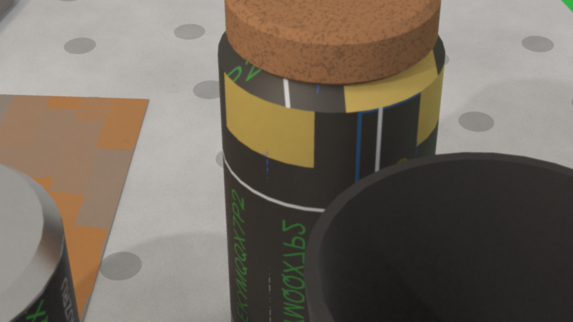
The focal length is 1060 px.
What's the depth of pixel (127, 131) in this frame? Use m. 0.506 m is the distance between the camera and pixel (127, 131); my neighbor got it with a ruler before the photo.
Depth: 0.506 m.
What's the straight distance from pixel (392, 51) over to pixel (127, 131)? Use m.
Straight line: 0.245 m.
